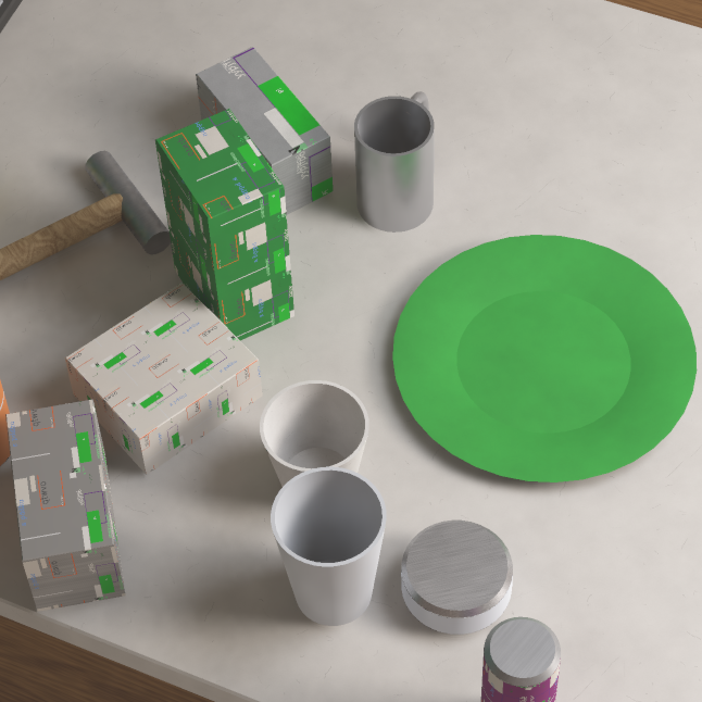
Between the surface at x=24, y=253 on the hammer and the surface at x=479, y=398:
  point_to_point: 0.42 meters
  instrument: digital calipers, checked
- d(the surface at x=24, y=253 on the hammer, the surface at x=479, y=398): 0.42 meters
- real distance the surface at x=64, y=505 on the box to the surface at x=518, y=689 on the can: 0.39 meters
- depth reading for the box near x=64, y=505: 1.61 meters
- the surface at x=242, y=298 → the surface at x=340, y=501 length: 0.23 meters
